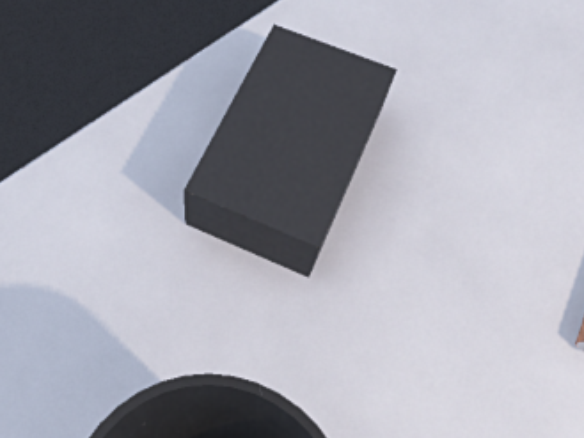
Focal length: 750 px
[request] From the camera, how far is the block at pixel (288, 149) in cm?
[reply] Its depth is about 28.4 cm.
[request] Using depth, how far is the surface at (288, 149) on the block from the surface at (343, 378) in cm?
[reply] Looks like 8.7 cm.
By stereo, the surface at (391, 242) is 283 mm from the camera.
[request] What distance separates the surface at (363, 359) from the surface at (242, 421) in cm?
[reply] 7.1 cm
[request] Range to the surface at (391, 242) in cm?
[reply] You said it's 28.3 cm.
